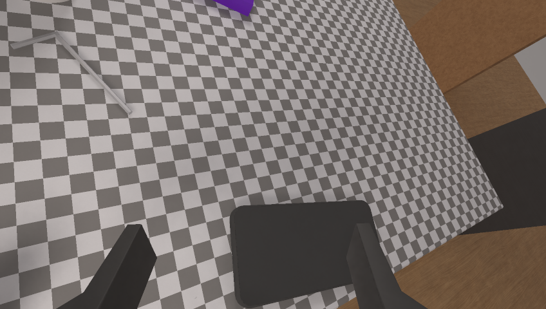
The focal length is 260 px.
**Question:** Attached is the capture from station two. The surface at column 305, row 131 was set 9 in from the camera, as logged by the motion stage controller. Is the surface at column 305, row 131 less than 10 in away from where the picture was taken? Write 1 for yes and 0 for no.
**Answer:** 1

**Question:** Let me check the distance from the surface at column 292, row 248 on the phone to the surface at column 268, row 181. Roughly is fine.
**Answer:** Approx. 2 in

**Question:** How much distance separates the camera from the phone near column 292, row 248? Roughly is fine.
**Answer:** Approx. 7 in

